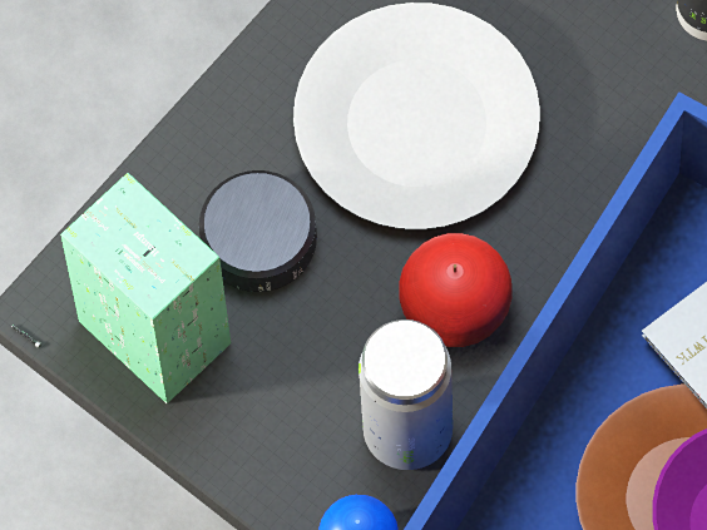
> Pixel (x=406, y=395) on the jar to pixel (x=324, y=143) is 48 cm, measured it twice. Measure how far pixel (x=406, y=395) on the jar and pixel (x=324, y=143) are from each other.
I'll go with the given 48 cm.
